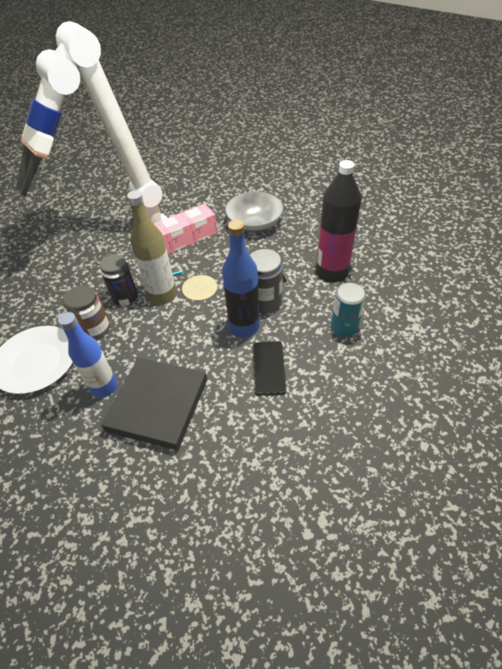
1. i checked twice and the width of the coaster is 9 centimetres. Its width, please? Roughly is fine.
9 centimetres
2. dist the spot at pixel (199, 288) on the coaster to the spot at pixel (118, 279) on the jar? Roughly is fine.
about 21 centimetres
